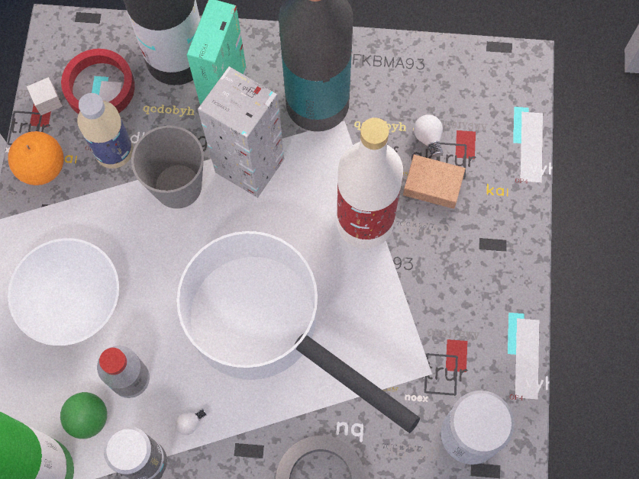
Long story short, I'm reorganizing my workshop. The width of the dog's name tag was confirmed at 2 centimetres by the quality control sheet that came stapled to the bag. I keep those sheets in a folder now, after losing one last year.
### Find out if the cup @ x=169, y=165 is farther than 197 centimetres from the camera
No

